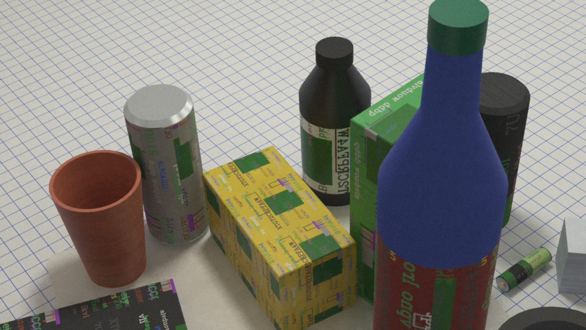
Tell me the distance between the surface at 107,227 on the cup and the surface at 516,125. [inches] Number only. 12.4
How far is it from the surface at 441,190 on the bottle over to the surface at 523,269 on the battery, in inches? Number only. 9.4
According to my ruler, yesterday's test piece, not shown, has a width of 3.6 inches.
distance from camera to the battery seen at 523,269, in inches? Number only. 27.4
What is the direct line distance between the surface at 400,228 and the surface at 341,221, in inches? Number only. 9.8
